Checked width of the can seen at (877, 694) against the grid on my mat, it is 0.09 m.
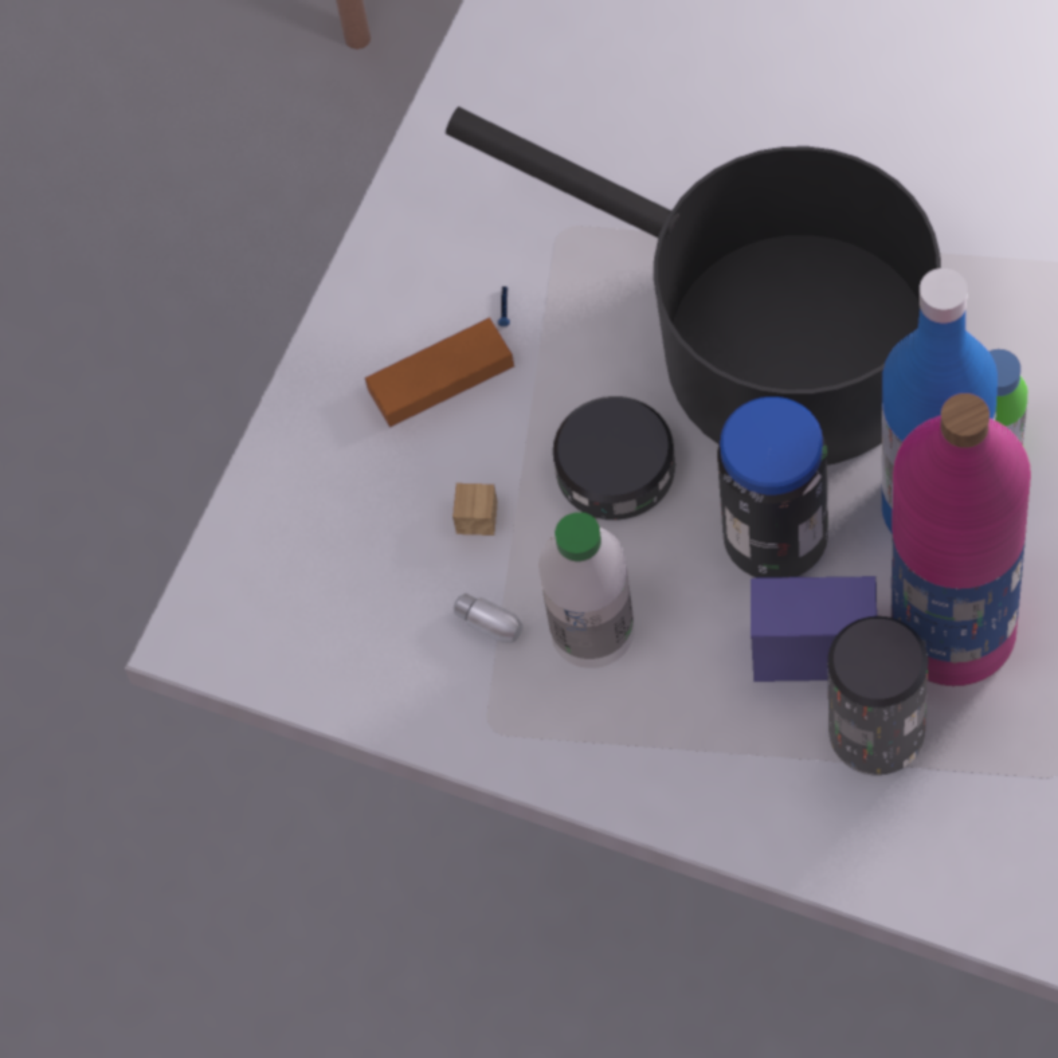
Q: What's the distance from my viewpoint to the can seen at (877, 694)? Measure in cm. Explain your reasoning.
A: Actual span = 9.0 cm (your figure)
Endpoints: (829, 695), (925, 695)
Apparent span = 925 - 829 = 96 px
Focal length ≈ 3630 px
Depth = focal length * actual span / apparent span = 3630 * 9.0 / 96 = 340.3 cm
